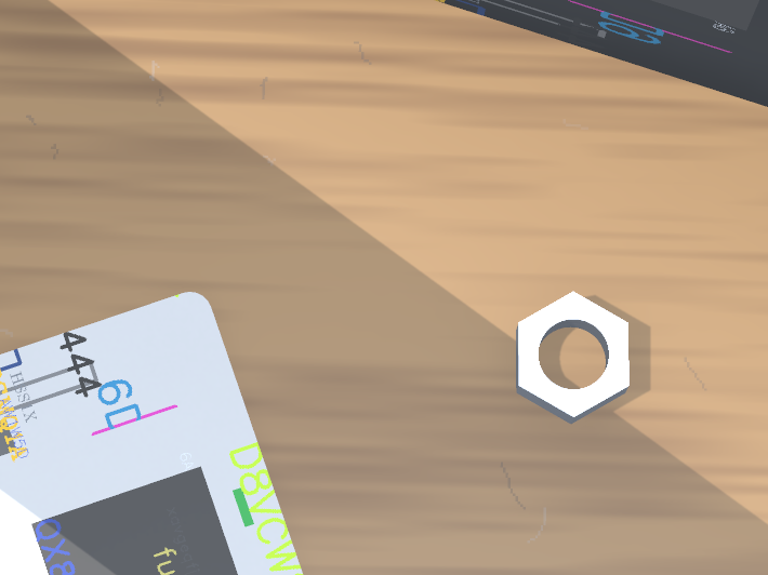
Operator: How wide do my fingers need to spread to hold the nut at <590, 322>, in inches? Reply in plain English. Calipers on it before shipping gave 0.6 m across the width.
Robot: I think there's been a mix-up: it looks like 0.6 in, not 0.6 m.
